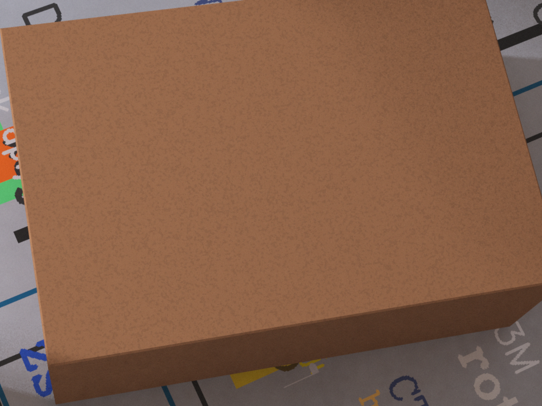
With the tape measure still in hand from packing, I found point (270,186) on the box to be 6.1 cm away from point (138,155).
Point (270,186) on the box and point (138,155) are 6.1 cm apart.
